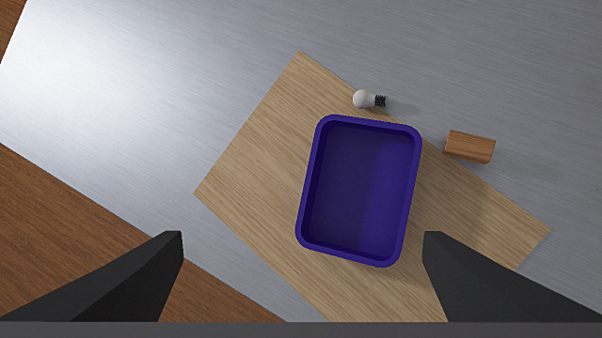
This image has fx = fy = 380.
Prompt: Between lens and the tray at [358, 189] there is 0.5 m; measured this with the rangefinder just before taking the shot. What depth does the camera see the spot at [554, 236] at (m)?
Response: 0.438 m

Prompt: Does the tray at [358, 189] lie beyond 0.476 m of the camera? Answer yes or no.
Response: Yes

